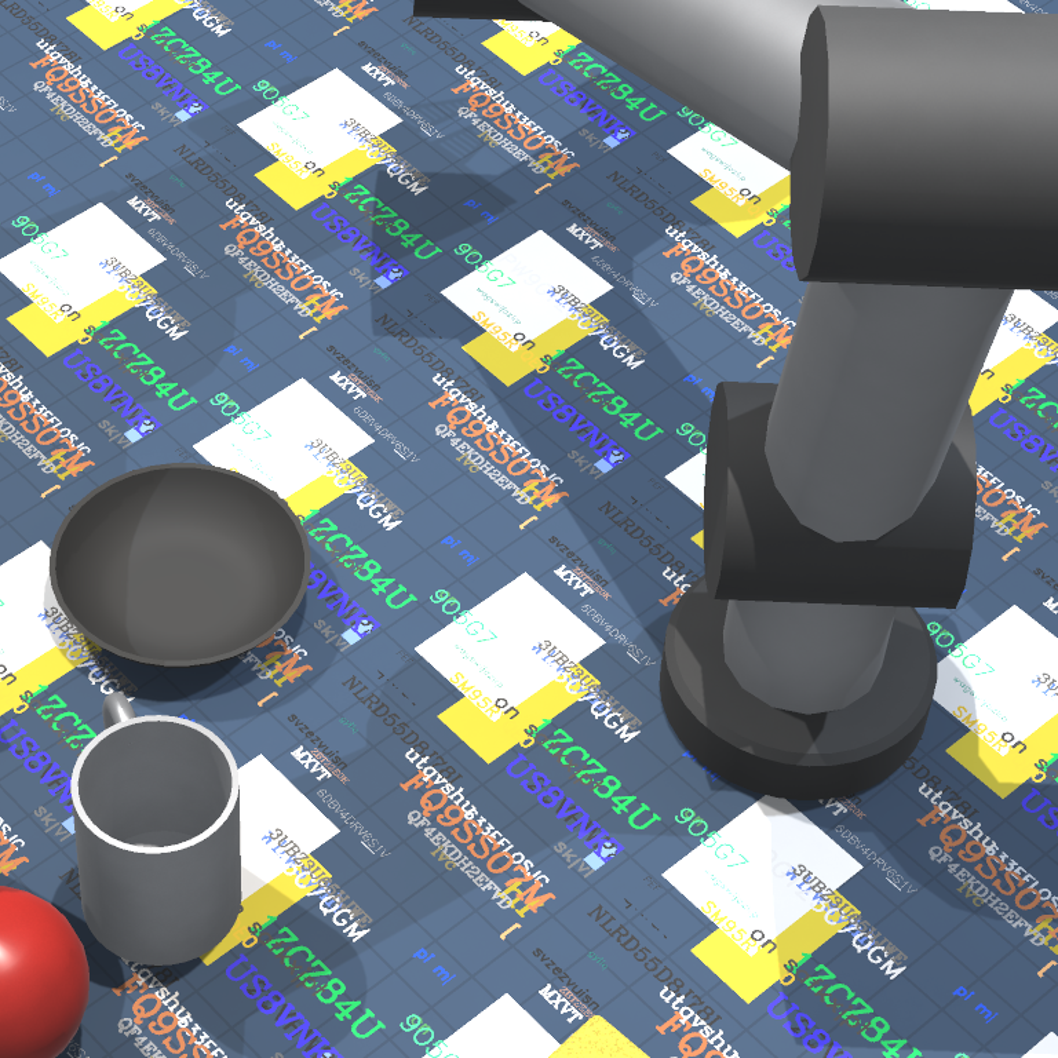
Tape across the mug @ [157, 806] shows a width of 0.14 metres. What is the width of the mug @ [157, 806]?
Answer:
0.14 metres
